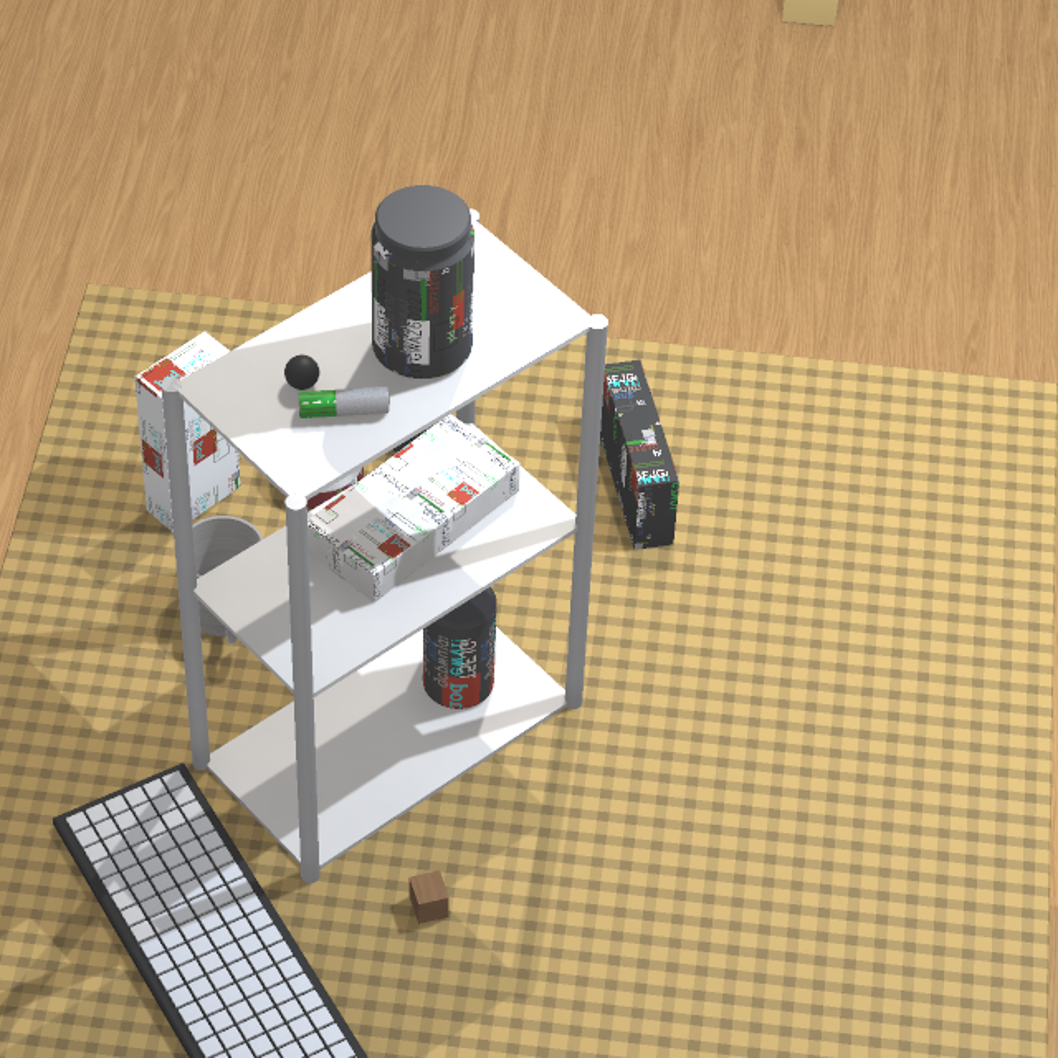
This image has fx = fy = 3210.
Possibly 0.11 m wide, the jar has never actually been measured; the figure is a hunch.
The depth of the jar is 2.46 m.
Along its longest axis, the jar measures 0.16 m.
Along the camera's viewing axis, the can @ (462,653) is 2.89 m out.
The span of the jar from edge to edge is 0.08 m.
